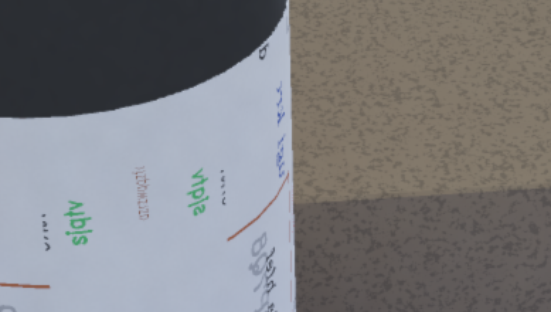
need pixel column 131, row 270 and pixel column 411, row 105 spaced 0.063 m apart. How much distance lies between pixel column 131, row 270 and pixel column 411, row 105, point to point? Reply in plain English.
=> A straight line from pixel column 131, row 270 to pixel column 411, row 105 would be 0.173 m long.
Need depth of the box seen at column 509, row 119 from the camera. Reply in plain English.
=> Relative to the camera, the box seen at column 509, row 119 sits at a depth of 0.438 m.
